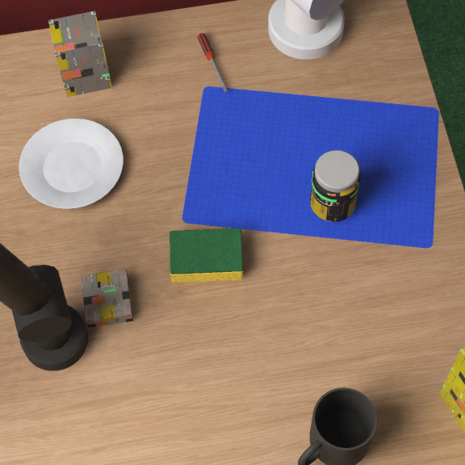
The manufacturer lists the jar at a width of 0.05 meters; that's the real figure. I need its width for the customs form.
0.05 meters
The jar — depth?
1.13 meters
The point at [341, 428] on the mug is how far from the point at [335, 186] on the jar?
0.25 meters
